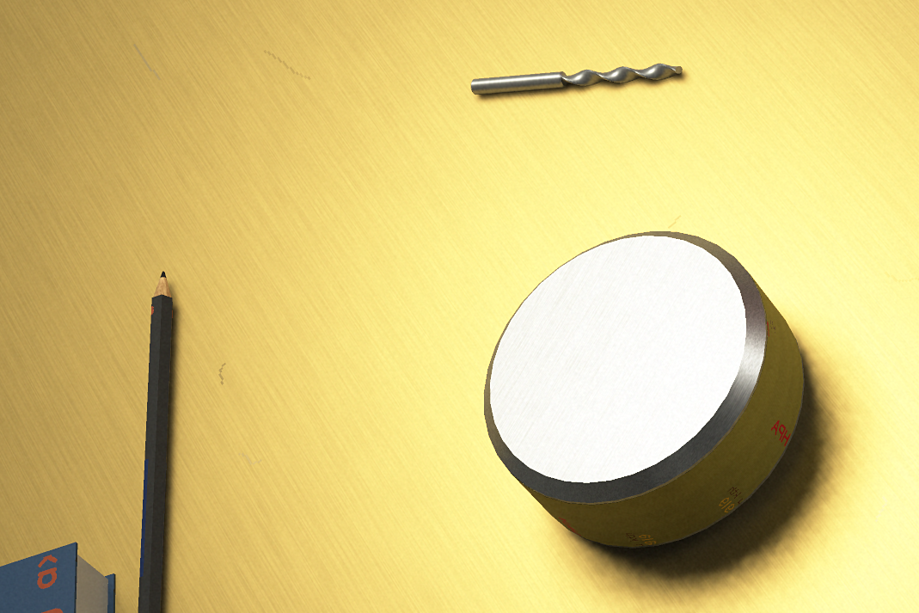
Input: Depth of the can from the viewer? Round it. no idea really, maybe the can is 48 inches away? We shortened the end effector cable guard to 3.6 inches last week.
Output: about 35 inches
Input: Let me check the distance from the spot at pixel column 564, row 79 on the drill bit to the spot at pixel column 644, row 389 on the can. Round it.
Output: about 6 inches
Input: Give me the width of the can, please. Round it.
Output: about 3 inches
